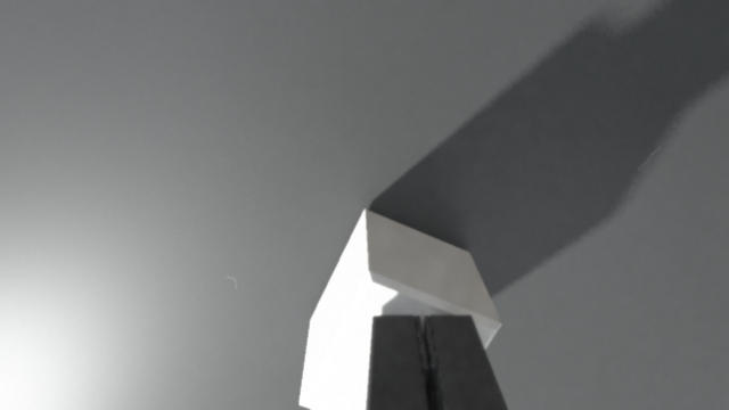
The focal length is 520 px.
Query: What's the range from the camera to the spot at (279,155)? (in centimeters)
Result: 13.1 centimetres
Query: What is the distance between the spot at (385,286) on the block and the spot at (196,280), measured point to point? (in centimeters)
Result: 6.4 centimetres
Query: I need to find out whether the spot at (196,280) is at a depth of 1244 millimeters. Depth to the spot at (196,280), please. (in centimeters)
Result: 14.4 centimetres
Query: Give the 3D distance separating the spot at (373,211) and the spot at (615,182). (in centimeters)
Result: 6.3 centimetres
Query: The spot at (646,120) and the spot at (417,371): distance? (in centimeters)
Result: 8.8 centimetres
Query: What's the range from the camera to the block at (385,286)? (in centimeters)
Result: 10.4 centimetres
